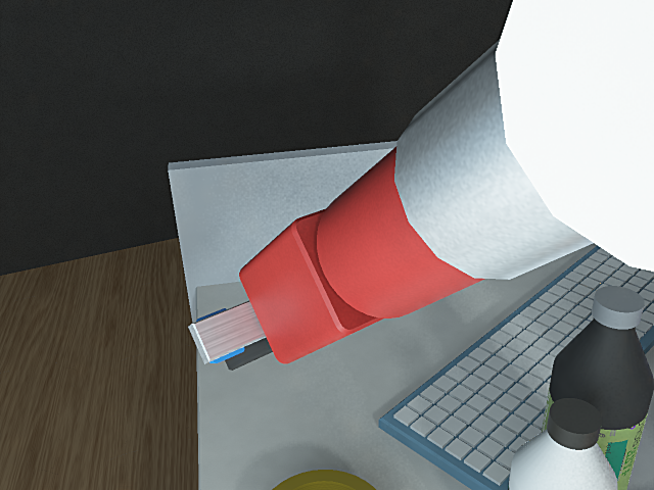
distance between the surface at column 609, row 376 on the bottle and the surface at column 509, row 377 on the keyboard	22 centimetres.
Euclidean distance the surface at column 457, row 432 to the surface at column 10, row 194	220 centimetres.
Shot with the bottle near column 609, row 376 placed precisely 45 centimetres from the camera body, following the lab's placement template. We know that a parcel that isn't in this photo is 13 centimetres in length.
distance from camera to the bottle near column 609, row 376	45 centimetres.
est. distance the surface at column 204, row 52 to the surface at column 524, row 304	192 centimetres.
